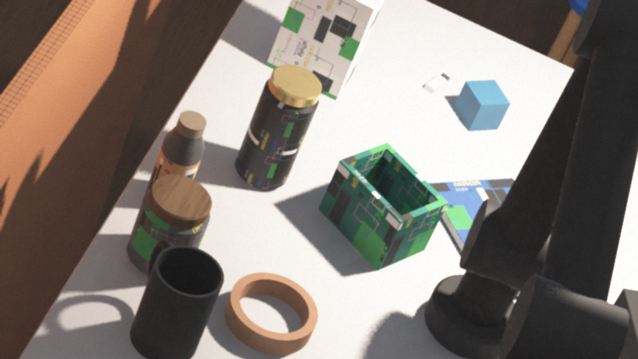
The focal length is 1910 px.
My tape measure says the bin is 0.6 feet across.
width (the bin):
0.6 feet
